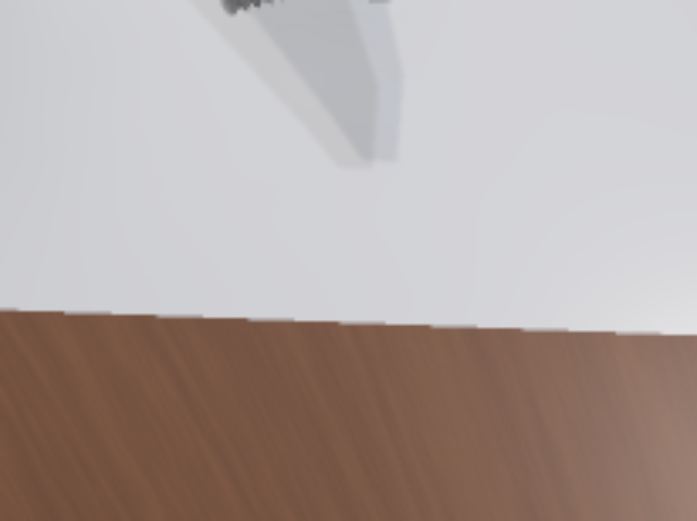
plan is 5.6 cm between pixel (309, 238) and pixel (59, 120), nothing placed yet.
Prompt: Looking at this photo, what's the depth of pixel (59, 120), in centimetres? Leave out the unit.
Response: 16

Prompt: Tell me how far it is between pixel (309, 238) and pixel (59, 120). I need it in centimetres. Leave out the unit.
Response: 4.7

